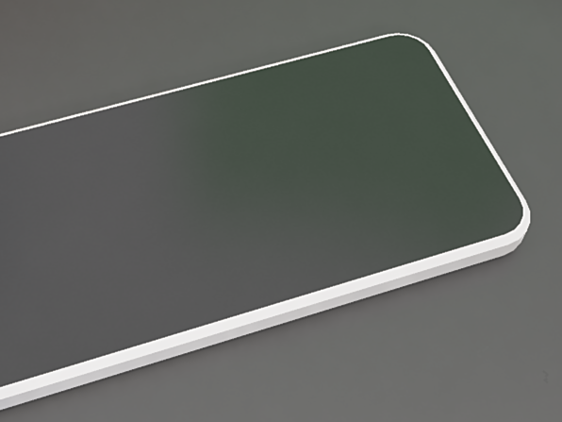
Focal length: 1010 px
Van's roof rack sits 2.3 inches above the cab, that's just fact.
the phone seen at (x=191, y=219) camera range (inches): 9.4
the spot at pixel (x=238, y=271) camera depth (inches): 9.1
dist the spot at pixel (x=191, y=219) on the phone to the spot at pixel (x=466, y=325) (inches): 2.7
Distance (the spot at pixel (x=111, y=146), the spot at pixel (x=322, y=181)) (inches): 2.1
